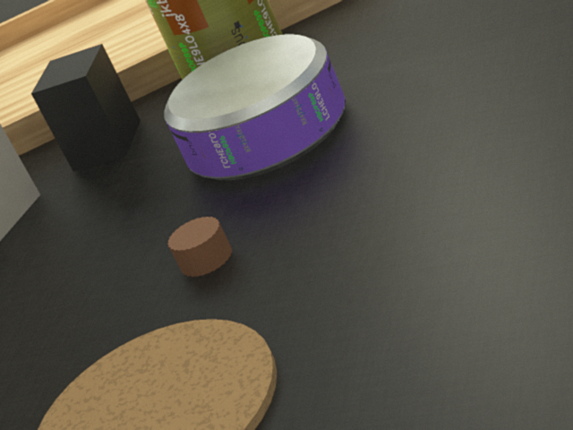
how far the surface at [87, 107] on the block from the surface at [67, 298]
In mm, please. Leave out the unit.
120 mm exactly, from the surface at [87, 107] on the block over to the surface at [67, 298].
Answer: 120
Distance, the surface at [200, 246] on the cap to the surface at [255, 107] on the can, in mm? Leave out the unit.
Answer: 73
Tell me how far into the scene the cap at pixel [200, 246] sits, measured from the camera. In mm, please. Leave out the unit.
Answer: 481
